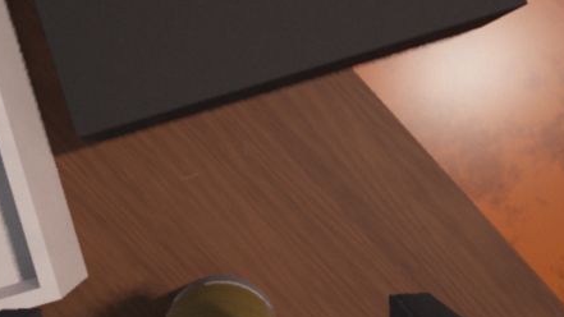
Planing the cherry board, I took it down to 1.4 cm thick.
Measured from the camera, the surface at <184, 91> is 23.2 cm away.
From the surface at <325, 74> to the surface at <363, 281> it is 12.5 cm.
